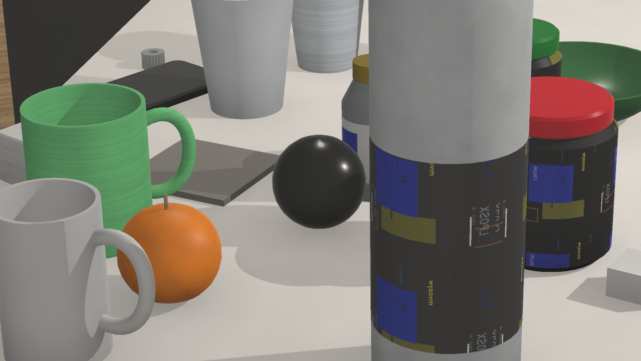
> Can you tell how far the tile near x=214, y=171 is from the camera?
around 1.213 meters
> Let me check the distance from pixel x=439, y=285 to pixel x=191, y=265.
around 0.197 meters
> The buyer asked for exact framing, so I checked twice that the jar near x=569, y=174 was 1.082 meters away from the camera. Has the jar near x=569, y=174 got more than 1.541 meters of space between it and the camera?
no
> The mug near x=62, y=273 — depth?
around 0.974 meters
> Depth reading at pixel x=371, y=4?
around 0.884 meters
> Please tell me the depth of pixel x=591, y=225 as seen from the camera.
around 1.105 meters
